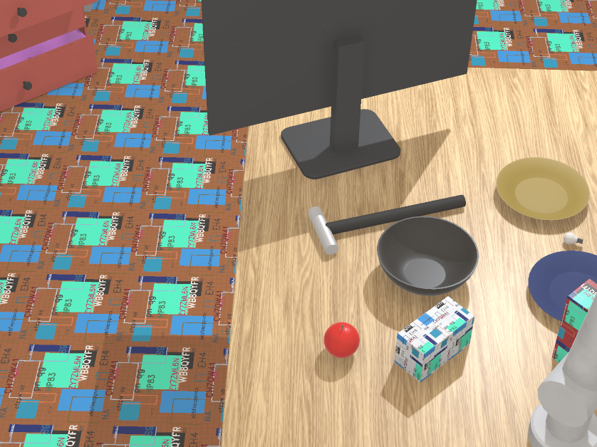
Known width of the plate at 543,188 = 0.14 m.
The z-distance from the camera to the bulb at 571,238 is 1.67 m.
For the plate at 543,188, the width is 0.14 m.
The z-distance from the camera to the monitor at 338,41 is 1.68 m.
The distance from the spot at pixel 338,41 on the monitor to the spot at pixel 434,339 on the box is 0.47 m.
